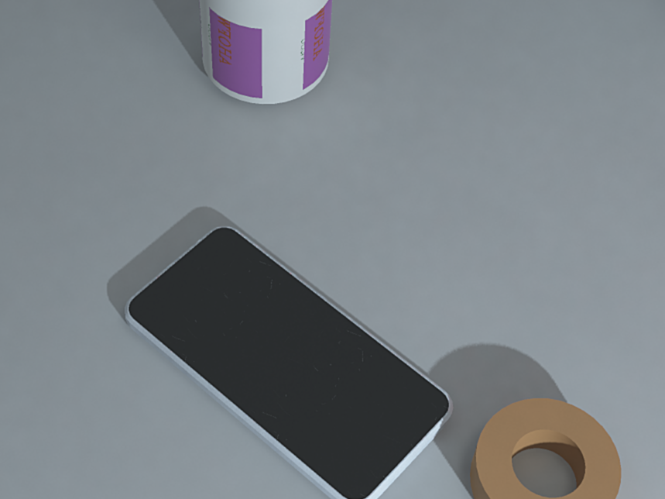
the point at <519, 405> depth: 55 cm
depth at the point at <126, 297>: 60 cm
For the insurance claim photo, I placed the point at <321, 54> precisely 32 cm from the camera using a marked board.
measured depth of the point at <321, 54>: 32 cm
